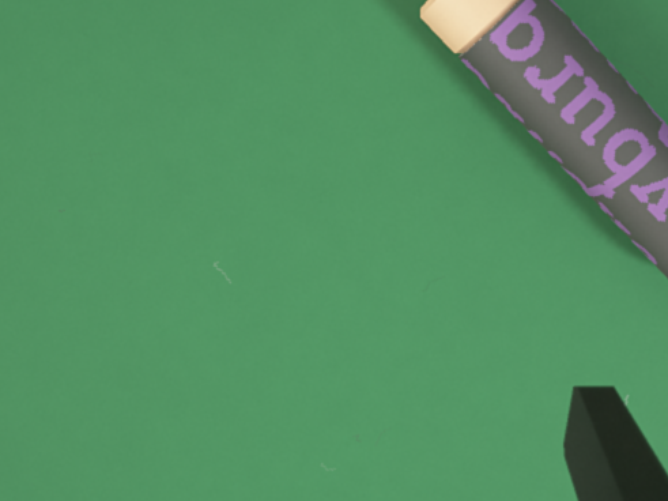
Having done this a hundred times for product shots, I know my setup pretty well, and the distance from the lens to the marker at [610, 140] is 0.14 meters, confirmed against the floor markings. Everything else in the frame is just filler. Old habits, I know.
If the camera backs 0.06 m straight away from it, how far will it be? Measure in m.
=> 0.2
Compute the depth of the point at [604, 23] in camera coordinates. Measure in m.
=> 0.153
